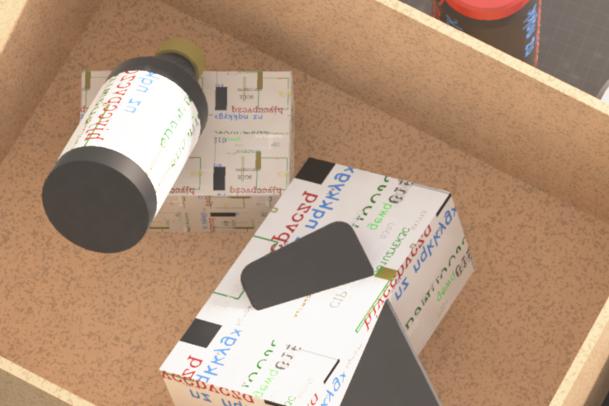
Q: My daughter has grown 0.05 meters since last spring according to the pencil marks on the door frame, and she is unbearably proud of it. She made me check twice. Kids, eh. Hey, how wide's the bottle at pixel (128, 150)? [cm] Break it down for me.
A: Distance ≈ 224.3 cm
Edges: (85, 114), (180, 170)
Size in pixels = √((180 − 85)² + (170 − 114)²) = 110 px
Focal length ≈ 3910 px
Real size = distance × size in pixels / focal length = 224.3 × 110 / 3910 = 6.3 cm
